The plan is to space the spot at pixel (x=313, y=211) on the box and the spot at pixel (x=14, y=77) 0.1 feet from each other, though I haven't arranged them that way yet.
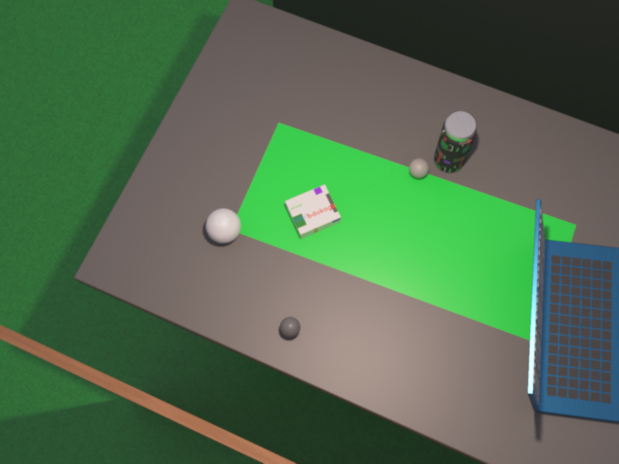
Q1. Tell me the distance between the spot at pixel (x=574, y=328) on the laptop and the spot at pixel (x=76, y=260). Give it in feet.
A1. 5

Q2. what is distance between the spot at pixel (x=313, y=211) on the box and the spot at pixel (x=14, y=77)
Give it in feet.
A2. 5.1

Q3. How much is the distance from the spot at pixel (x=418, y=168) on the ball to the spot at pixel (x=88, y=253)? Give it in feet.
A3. 2.2

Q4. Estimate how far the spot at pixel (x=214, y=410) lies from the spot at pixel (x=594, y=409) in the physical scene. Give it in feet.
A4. 3.8

